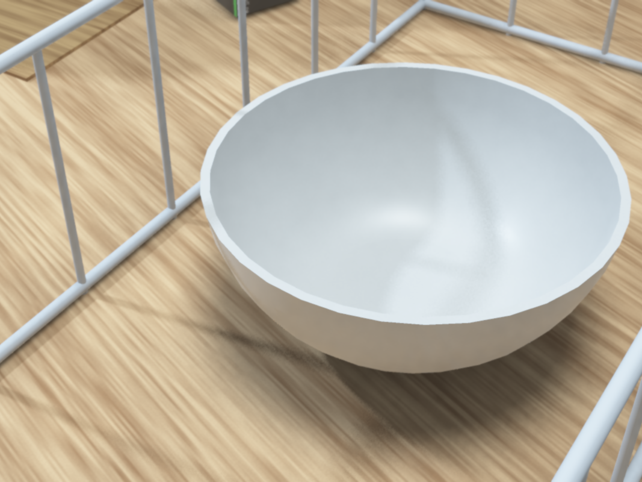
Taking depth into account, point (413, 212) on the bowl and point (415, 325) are 0.12 m apart.
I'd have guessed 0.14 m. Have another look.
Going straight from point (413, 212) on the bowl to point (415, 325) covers 0.12 m.
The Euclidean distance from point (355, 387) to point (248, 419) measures 0.04 m.
